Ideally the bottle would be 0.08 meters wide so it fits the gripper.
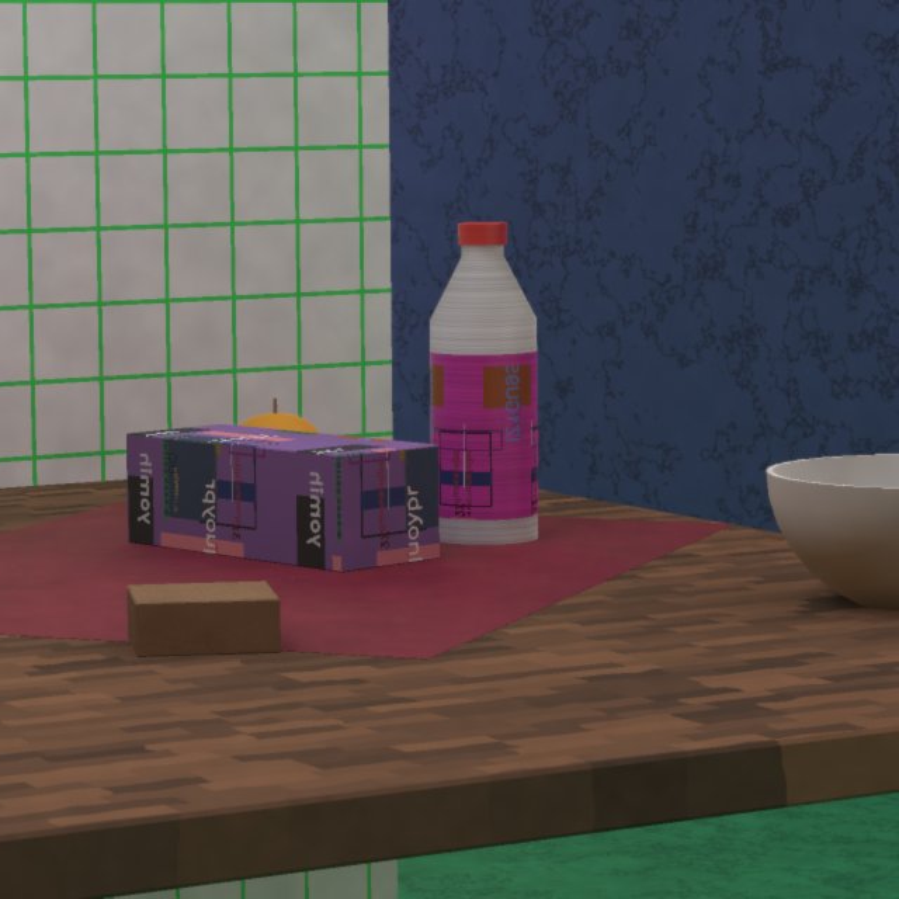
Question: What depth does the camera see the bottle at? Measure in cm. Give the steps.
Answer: Real size ≈ 6.6 cm
Edge pixels: (430, 383), (537, 383)
Apparent size = 537 - 430 = 107 px
Focal length ≈ 3360 px
Distance = focal length · real size / apparent size = 3360 · 6.6 / 107 = 207.3 cm
